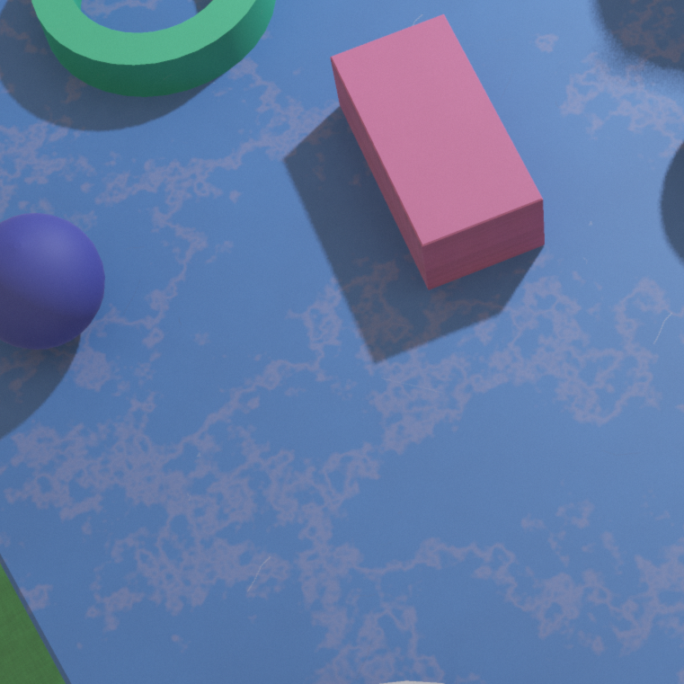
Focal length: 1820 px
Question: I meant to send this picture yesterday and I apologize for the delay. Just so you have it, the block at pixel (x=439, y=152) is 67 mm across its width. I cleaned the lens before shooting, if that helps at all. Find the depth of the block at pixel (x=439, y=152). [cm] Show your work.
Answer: Actual size = 6.7 cm (your figure)
Edge pixels: (375, 180), (499, 121)
Apparent size = sqrt((499 - 375)**2 + (180 - 121)**2) = 137 px
Distance = focal length * actual size / apparent size = 1820 * 6.7 / 137 = 89.0 cm
